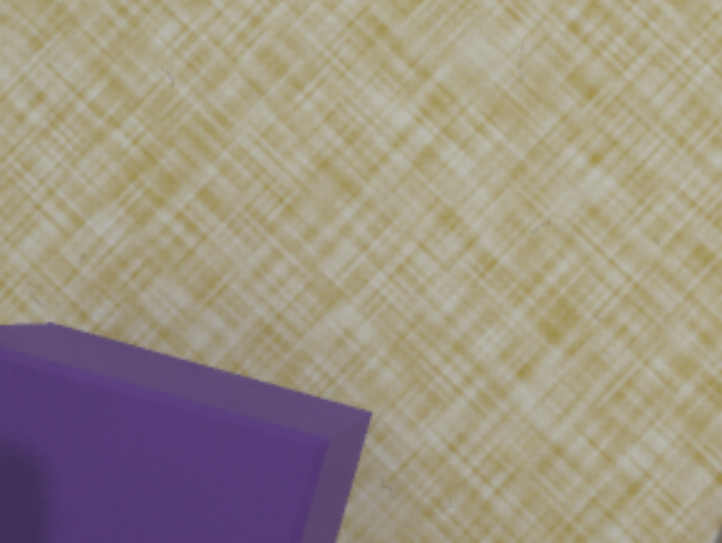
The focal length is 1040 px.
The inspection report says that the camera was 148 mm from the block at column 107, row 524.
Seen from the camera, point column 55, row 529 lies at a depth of 149 mm.
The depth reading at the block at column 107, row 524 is 148 mm.
